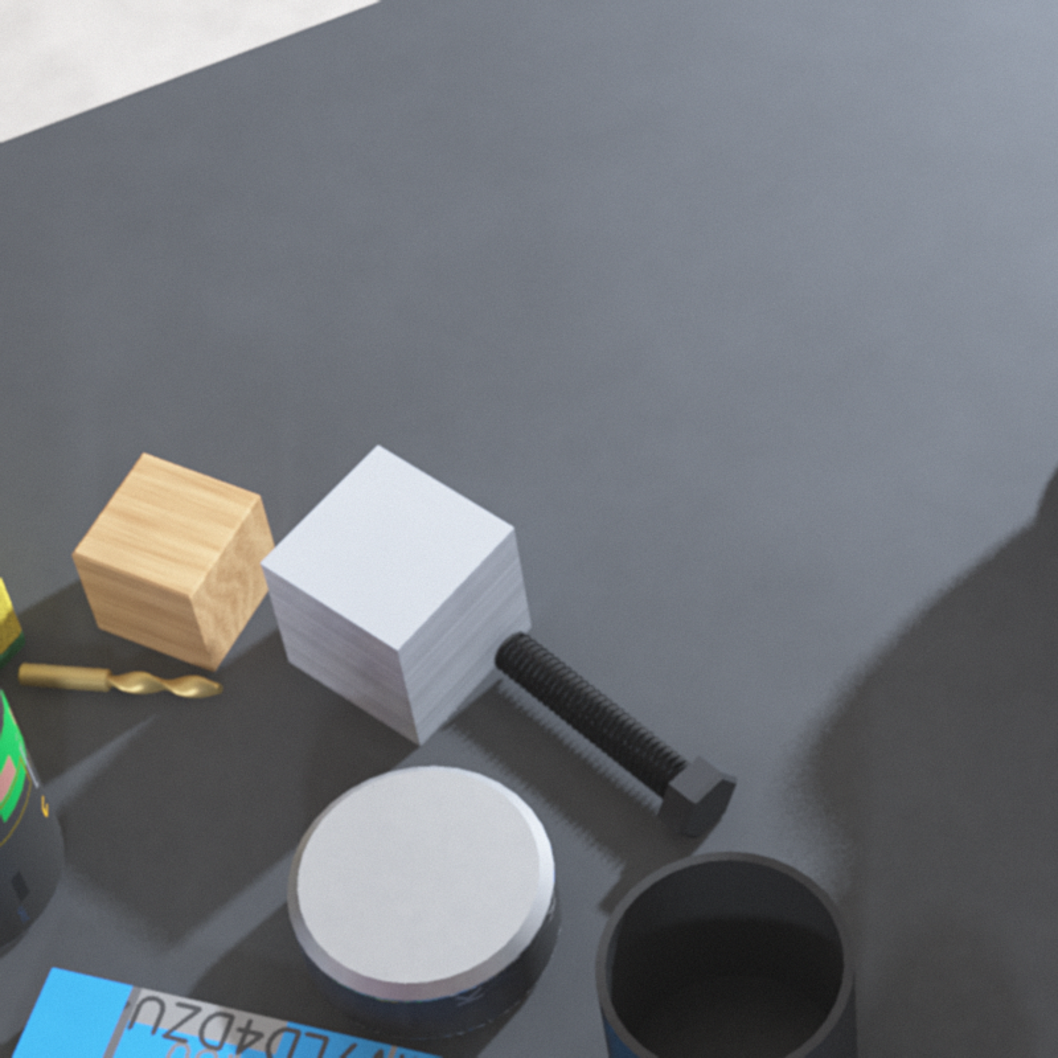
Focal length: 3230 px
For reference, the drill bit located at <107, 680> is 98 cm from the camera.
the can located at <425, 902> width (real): 7.4 cm.
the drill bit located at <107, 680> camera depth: 98 cm.
